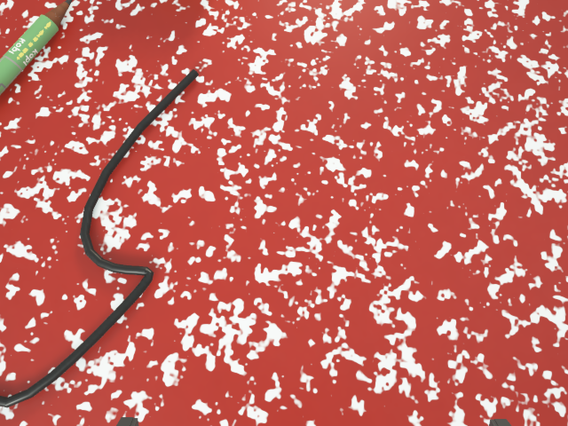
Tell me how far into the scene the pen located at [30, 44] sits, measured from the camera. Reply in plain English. Approximately 26.1 cm.
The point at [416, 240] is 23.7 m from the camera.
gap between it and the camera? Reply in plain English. About 23.7 cm, going by the photo. Is 23.7 m a typo?
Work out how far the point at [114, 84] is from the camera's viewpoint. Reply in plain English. 26.4 cm, roughly.
